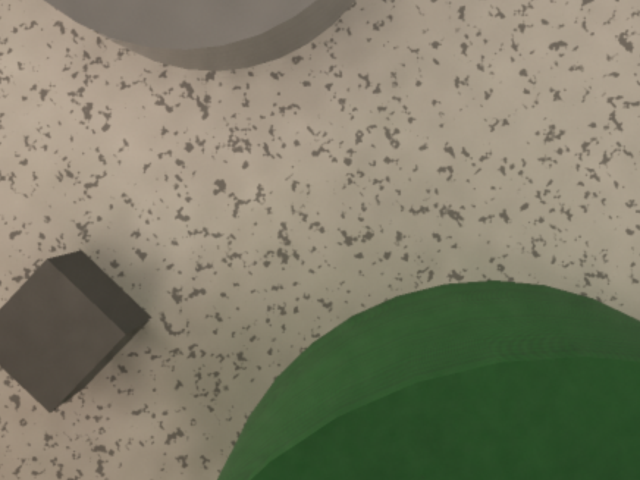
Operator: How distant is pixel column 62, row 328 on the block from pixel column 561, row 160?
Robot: 9.2 cm
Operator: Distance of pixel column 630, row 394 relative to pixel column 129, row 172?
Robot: 9 cm
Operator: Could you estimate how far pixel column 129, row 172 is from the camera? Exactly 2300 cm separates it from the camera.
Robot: That 2300 cm doesn't fit this picture. I'd estimate 11.5 cm.
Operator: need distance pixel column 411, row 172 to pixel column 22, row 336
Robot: 7.3 cm
